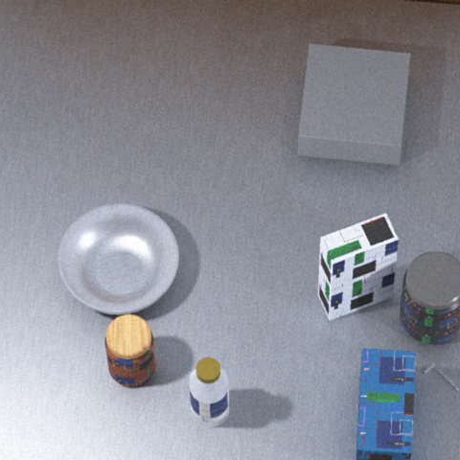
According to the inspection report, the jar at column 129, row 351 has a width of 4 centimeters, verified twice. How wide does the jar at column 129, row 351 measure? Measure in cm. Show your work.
Real size = 4.0 cm (given)
No estimate is needed, so the answer is 4.0 cm.
